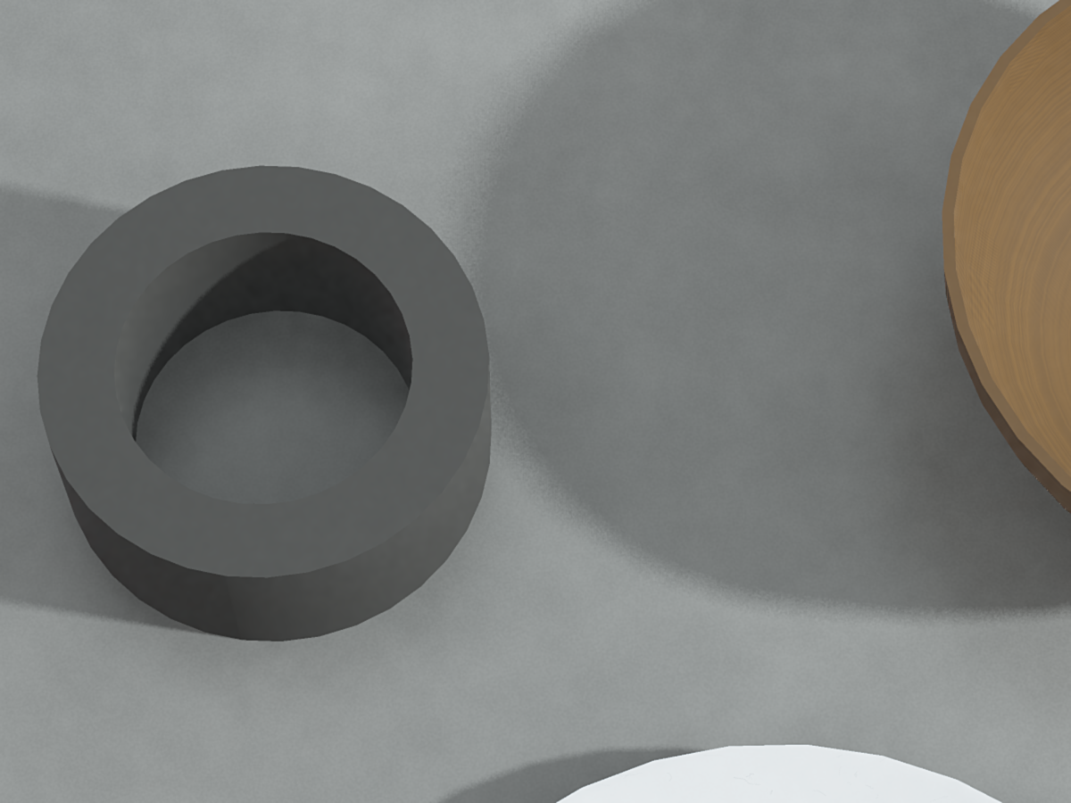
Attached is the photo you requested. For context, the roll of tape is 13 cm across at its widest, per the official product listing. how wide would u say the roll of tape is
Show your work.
True size = 13.0 cm (given)
So the width is 13.0 cm.
